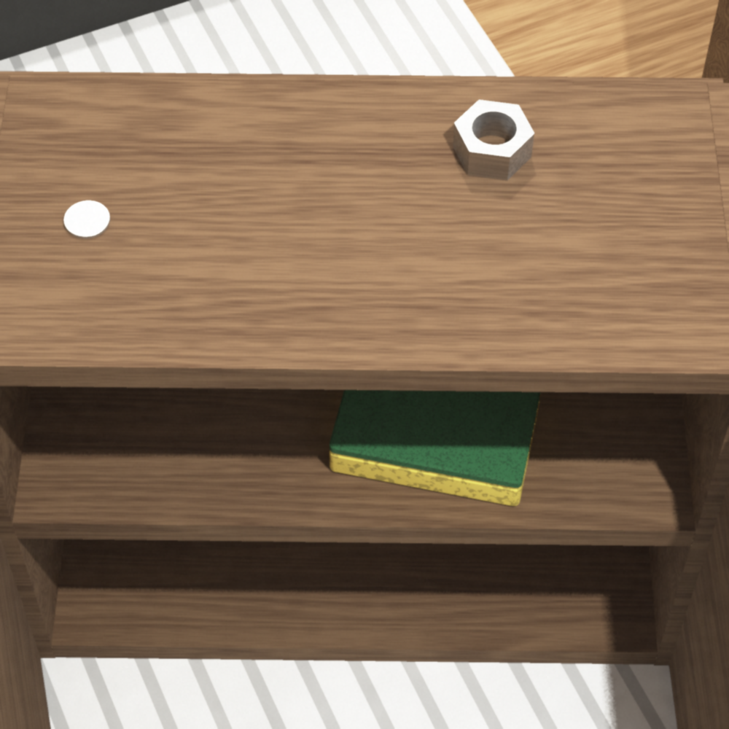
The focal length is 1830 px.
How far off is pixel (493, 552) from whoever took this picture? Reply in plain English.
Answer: Around 104.8 cm.
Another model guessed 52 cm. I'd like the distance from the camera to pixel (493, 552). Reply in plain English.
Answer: Depth: 104.8 cm.
